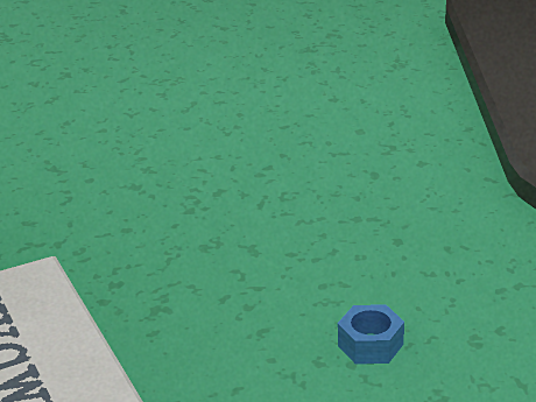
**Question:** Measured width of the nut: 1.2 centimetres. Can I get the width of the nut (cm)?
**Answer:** 1.2 centimetres

